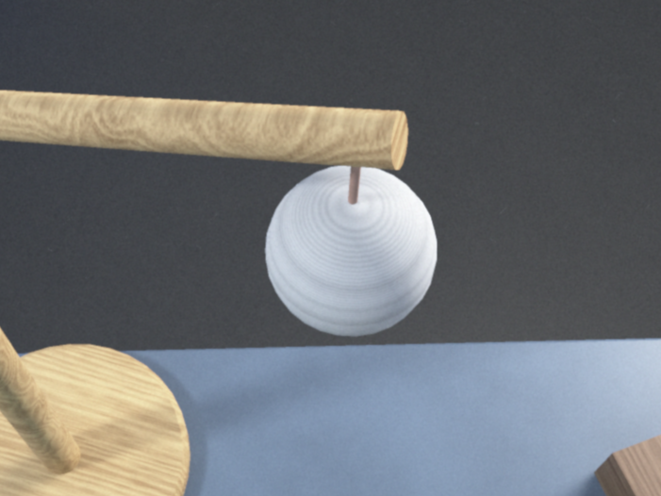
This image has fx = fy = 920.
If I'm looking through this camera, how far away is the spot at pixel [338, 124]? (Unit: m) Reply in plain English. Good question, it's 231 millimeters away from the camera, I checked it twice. It's 0.231 m.
